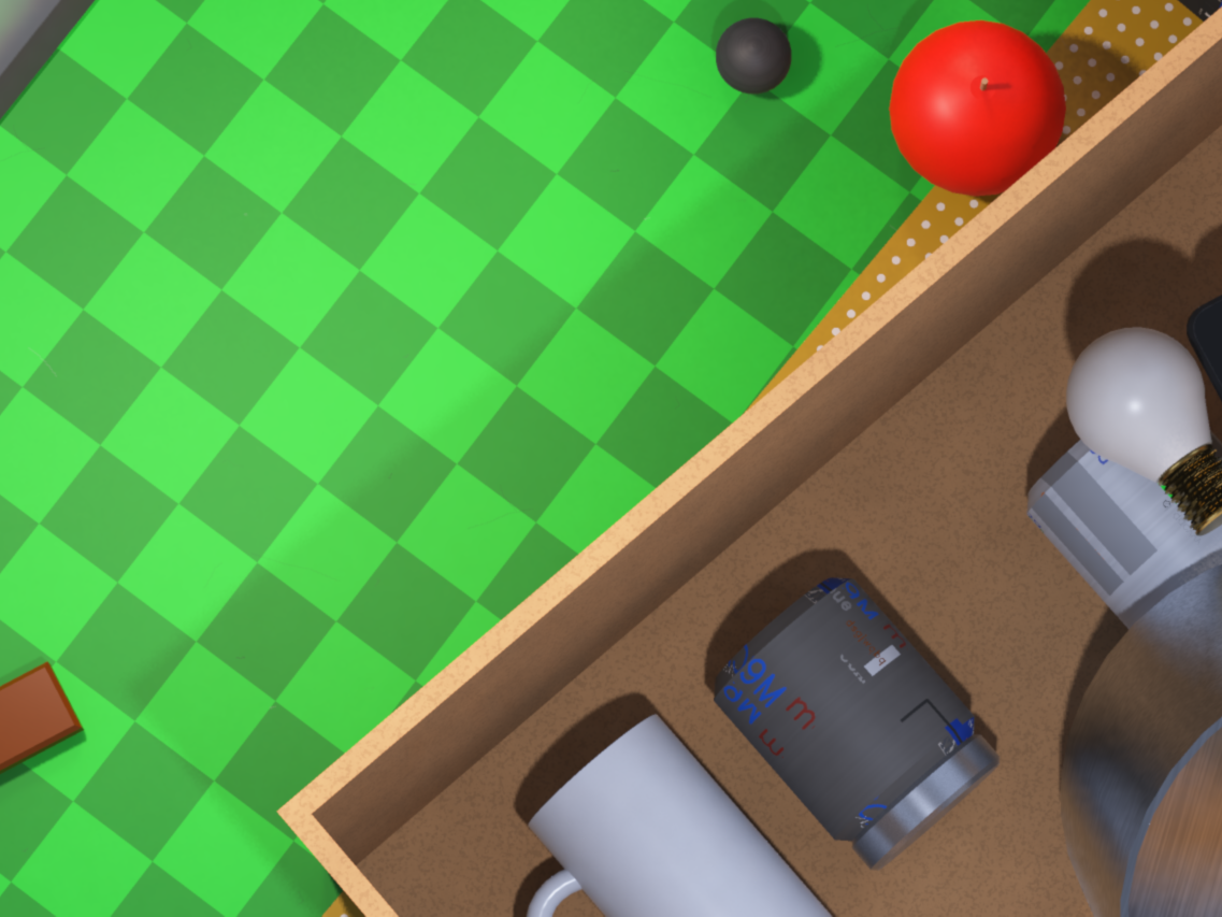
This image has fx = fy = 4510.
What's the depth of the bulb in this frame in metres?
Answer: 1.69m
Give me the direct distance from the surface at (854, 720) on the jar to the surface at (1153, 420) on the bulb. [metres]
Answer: 0.16m
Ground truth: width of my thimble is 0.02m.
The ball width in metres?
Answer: 0.03m
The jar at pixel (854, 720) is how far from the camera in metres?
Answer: 1.72m
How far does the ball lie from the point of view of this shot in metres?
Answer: 1.82m
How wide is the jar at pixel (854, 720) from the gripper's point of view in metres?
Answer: 0.1m
